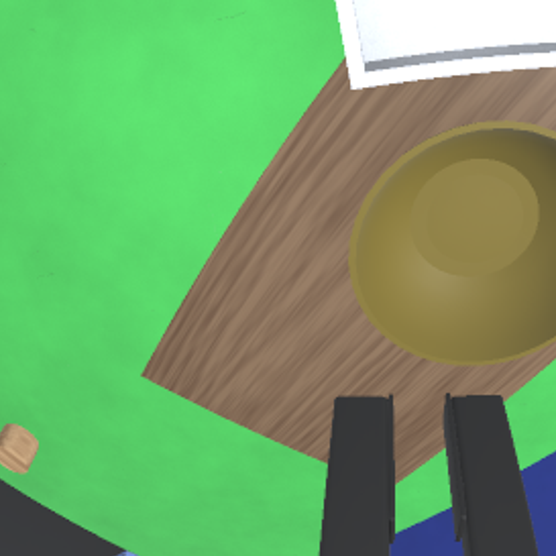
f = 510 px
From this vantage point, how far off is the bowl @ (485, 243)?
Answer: 23.7 cm
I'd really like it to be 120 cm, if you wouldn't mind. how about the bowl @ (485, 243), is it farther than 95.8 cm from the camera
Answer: no
